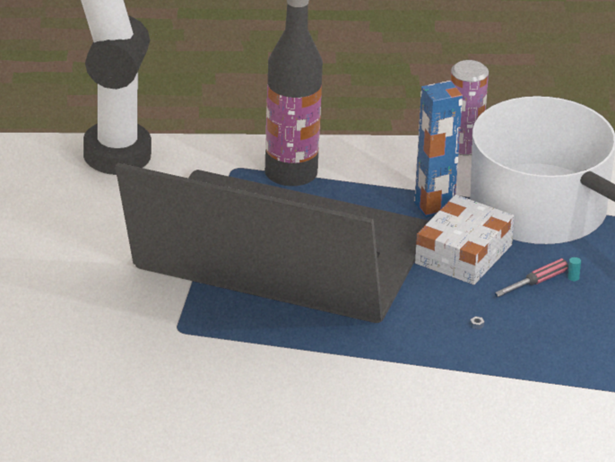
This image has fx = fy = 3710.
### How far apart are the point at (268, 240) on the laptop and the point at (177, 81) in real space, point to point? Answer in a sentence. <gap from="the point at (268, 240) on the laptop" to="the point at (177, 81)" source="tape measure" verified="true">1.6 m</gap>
The straight-line distance between the point at (268, 240) on the laptop and the point at (177, 81) is 1.6 m.

